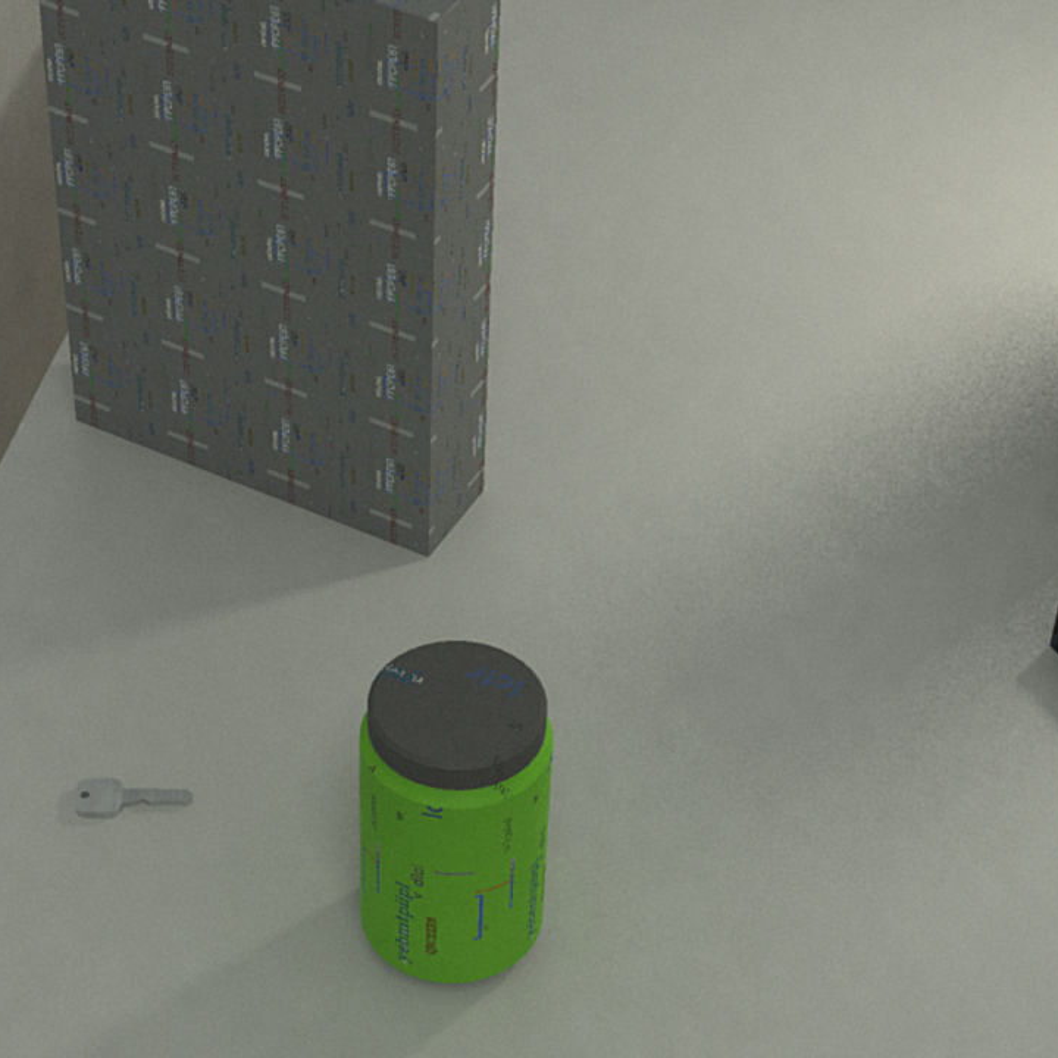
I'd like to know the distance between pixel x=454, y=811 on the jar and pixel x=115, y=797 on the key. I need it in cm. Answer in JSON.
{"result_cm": 20.1}
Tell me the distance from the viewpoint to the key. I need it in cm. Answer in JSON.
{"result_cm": 123.8}
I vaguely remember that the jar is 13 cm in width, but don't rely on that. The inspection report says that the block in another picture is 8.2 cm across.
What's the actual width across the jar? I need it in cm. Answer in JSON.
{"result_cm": 7.2}
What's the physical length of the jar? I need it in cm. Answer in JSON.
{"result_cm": 14}
